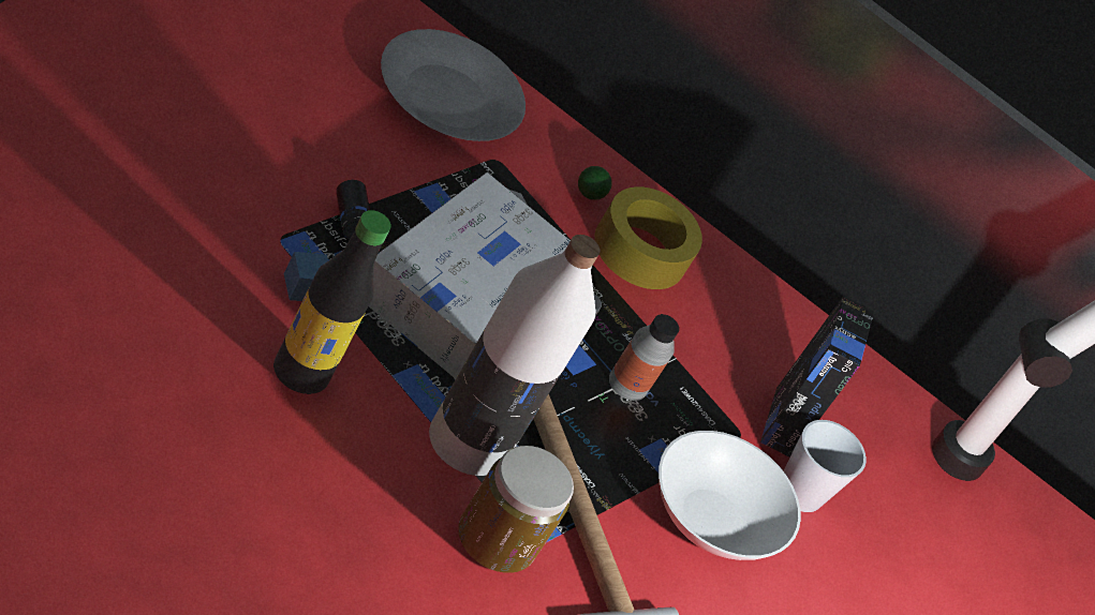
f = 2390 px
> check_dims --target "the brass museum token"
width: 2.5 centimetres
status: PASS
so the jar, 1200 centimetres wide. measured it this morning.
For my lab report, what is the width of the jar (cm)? I think there's been a mix-up: it looks like 8 centimetres, not 1200 centimetres.
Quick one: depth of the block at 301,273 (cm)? 248 centimetres.
